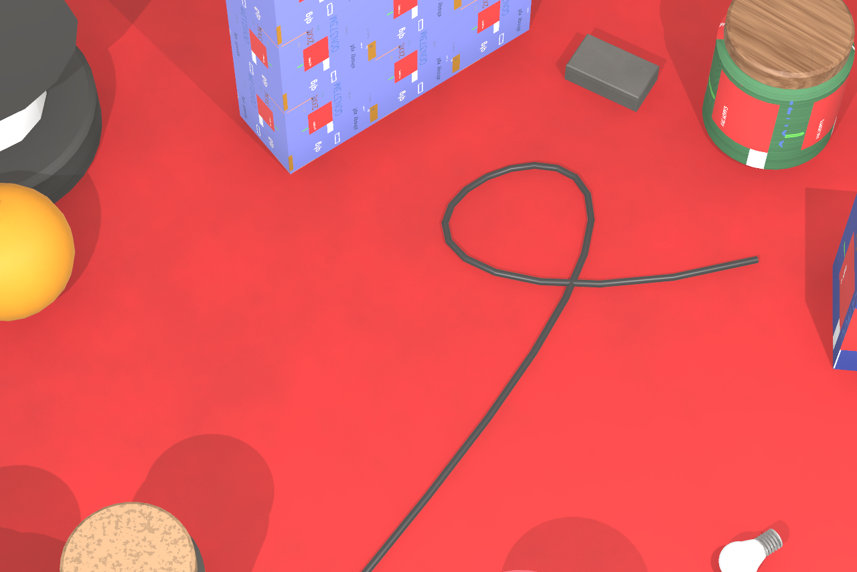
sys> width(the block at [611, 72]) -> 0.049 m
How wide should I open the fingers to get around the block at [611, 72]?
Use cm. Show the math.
Physical span = 4.9 cm (given)
So the width is 4.9 cm.
